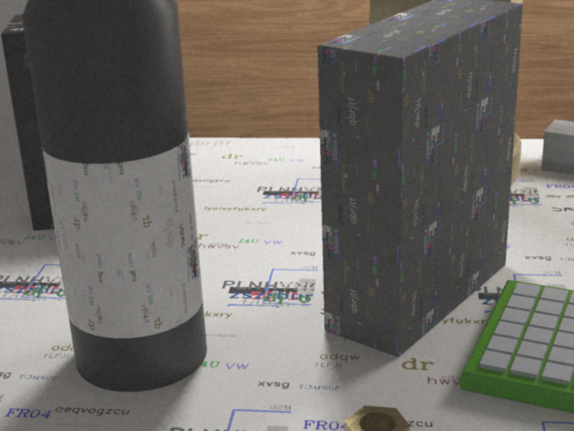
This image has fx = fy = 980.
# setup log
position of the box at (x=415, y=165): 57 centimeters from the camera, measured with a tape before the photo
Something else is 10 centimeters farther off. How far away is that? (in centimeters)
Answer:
Going by the figure you gave, it's 67 centimeters.
